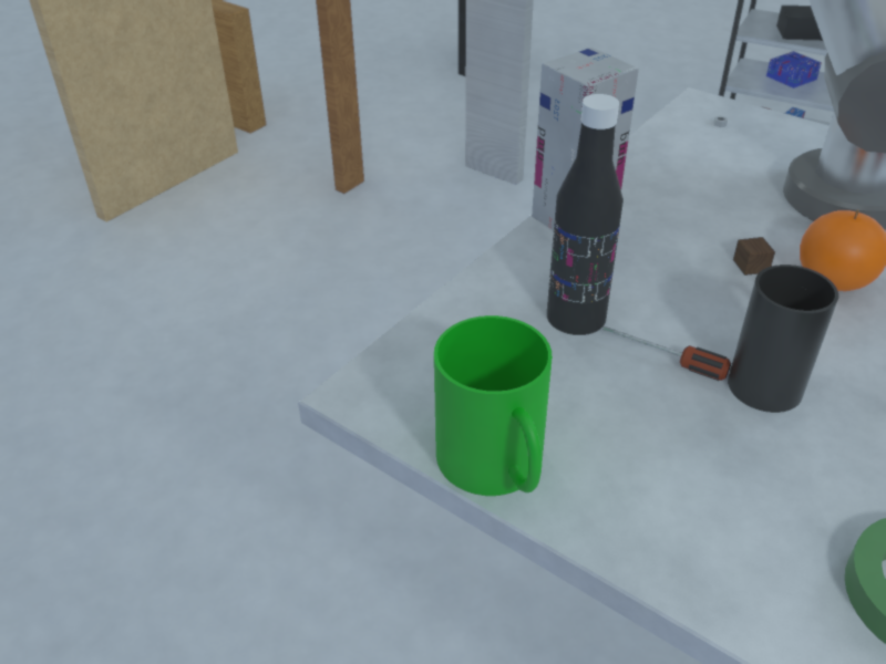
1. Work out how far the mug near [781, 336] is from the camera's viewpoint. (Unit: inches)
28
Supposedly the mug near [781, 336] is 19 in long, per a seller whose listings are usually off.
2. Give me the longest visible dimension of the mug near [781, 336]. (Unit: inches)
5
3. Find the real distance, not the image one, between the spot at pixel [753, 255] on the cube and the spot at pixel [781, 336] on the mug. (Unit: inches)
8
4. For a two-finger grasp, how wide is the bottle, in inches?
2
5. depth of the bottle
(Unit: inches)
30
